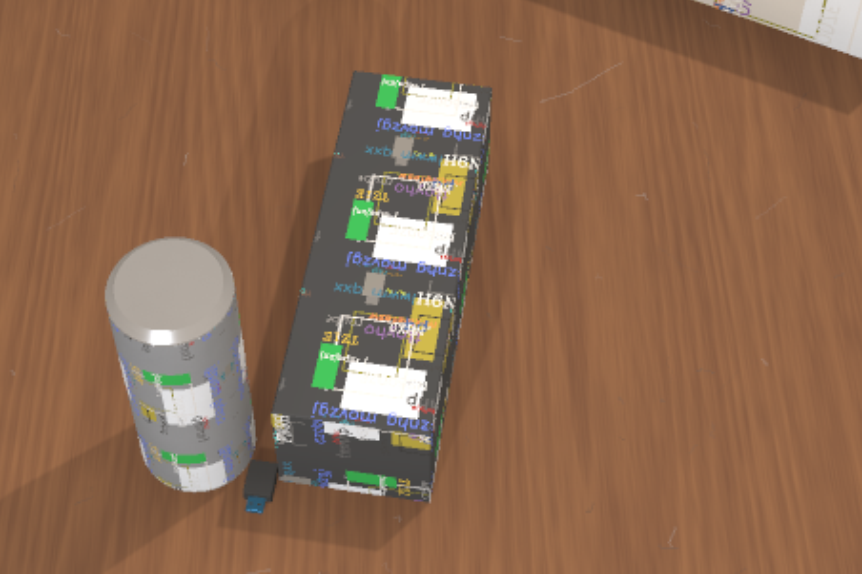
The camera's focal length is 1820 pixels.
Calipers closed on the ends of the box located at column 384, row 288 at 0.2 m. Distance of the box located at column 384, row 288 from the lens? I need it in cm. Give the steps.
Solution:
Real size ~ 20.0 cm (from the question)
Opposite edges: (345, 489), (415, 79)
Apparent size = sqrt((415 - 345)**2 + (489 - 79)**2) = 416 px
Distance from the camera = focal length * real size / apparent size = 1820 * 20.0 / 416 = 87.5 cm
